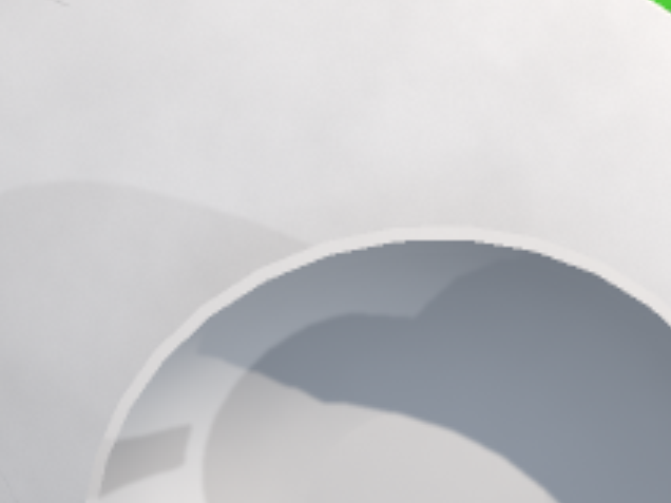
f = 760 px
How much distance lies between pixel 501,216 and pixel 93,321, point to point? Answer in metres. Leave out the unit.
0.122
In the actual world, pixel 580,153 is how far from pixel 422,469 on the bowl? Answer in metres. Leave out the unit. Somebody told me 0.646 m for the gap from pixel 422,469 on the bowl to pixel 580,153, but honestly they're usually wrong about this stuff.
0.101
